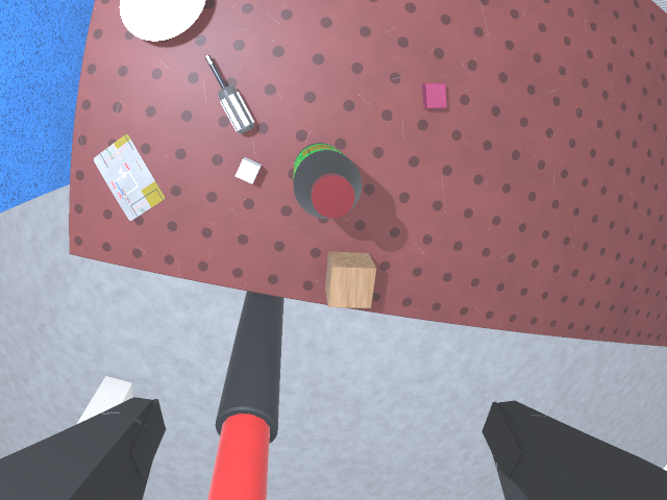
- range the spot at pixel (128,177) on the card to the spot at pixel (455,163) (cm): 37
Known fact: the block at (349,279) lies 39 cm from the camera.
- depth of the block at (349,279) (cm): 39
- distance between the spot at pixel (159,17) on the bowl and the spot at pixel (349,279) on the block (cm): 34
